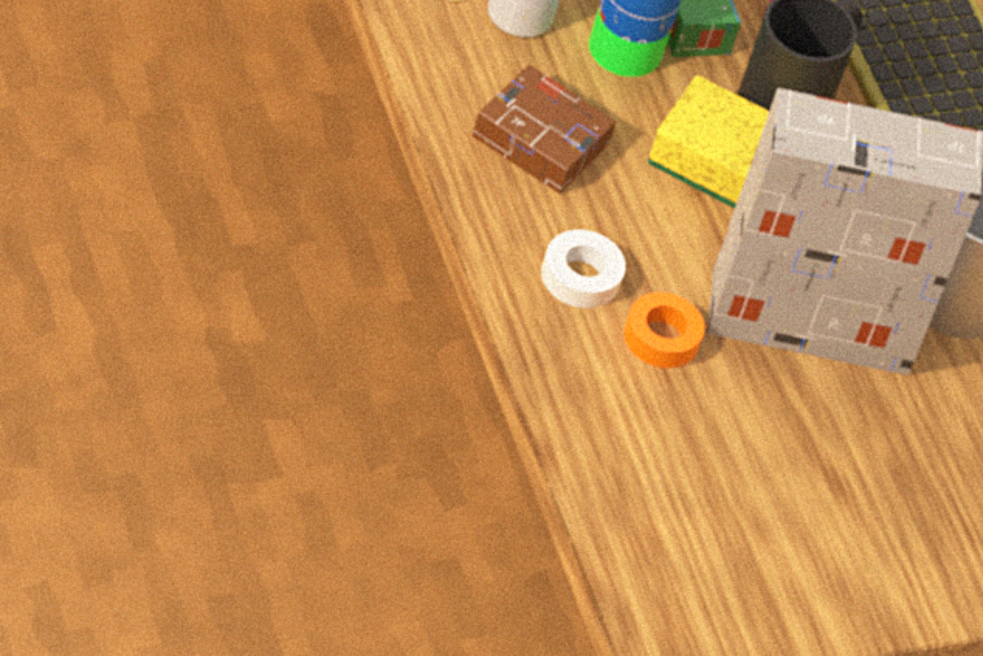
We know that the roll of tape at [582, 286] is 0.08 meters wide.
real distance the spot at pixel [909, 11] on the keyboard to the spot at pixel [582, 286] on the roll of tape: 0.6 meters
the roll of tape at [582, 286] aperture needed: 0.08 meters
